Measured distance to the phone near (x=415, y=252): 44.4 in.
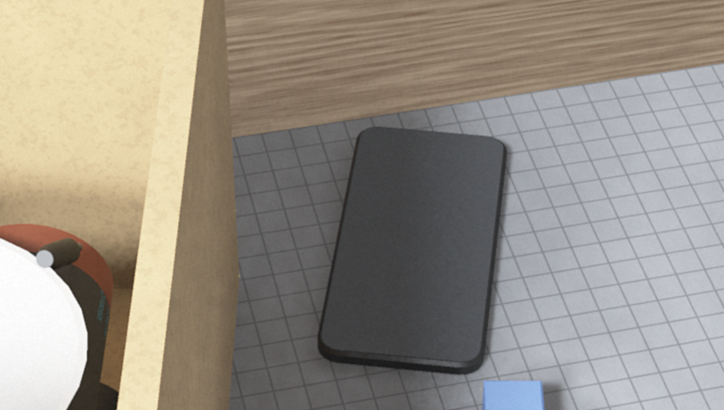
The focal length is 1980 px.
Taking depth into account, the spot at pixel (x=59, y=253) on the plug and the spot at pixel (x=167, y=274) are 6.1 in apart.
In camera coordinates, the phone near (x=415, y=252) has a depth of 44.4 in.
